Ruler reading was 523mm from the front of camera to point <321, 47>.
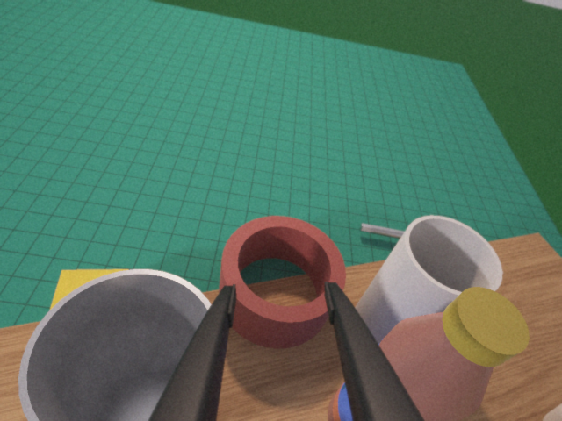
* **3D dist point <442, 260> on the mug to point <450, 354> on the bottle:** 109mm
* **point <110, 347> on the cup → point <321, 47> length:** 477mm
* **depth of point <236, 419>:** 195mm
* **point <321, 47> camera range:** 523mm
